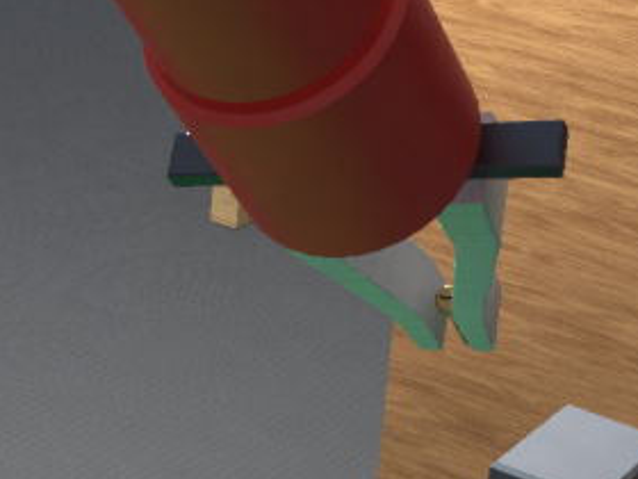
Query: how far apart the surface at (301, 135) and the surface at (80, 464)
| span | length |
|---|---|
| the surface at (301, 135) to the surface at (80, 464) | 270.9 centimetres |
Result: No need to estimate: it's 270.9 centimetres.
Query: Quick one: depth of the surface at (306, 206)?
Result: That's 54.3 centimetres.
